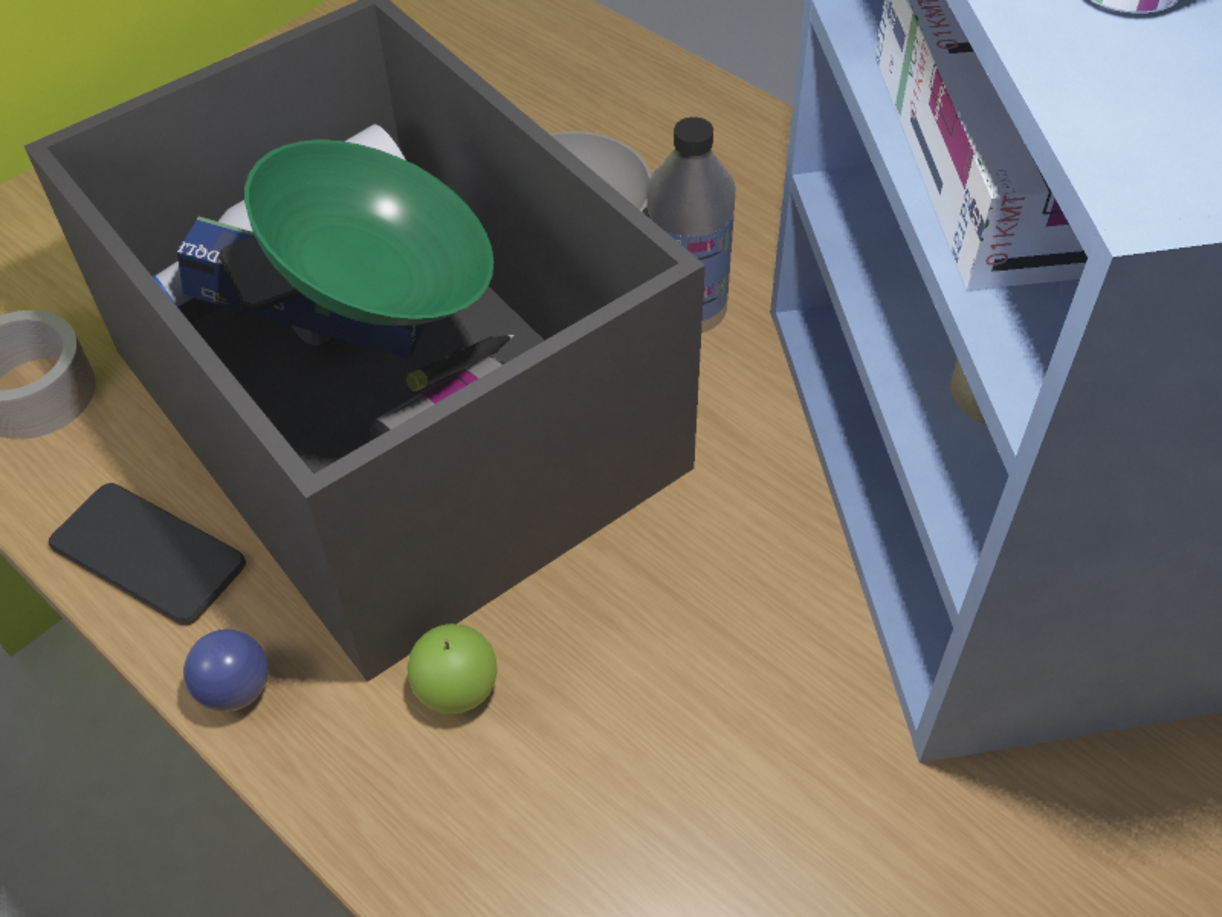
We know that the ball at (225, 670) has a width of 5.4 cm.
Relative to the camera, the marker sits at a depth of 99.8 cm.
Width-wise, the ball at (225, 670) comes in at 5.4 cm.
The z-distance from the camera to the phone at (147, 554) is 99.6 cm.
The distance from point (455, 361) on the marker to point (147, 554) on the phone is 26.9 cm.
